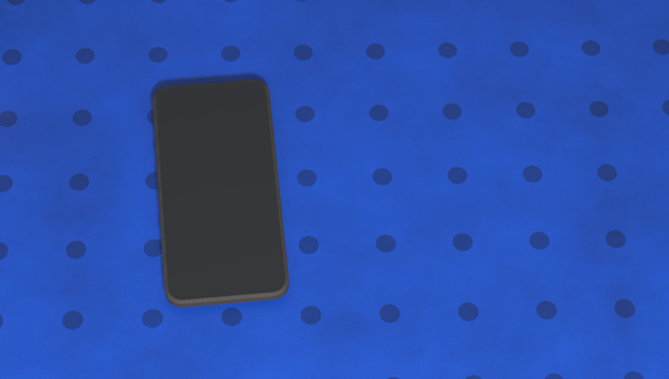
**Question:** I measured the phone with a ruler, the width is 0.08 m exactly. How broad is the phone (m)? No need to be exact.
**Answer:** 0.08 m

